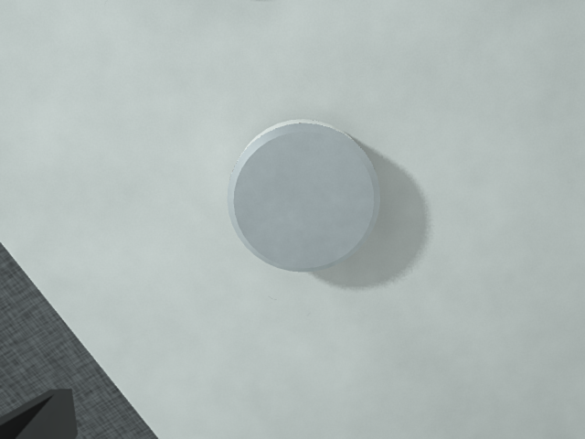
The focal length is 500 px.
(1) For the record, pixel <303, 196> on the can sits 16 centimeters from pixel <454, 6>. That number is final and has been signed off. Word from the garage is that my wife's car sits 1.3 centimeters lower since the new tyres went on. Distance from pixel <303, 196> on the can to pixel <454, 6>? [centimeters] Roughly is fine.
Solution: 16
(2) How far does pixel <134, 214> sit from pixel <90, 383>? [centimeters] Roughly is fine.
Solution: 139
